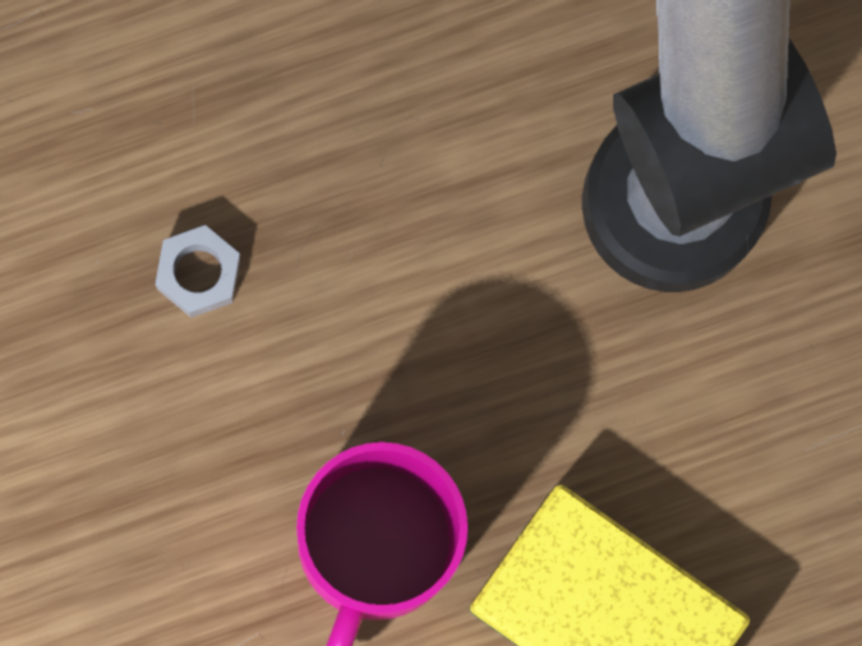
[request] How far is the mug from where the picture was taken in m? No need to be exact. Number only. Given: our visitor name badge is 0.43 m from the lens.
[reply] 1.2
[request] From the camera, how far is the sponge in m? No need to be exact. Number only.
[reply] 1.2
